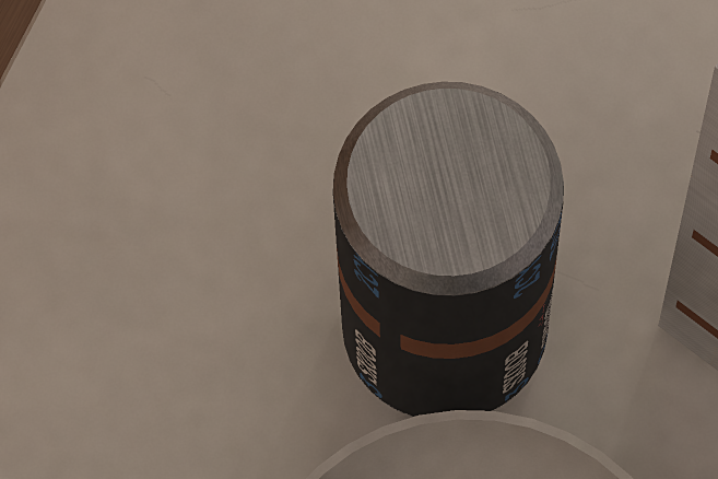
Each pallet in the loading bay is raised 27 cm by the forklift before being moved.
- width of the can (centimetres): 7
